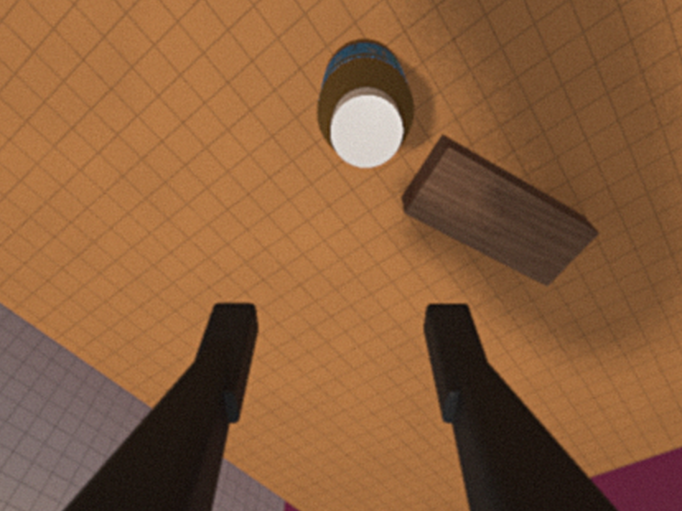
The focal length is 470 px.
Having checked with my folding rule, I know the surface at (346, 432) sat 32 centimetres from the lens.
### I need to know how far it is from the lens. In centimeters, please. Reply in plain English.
I'll go with the given 32 centimetres.

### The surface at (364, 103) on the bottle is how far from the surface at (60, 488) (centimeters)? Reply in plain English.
Straight line: 37.1 centimetres.

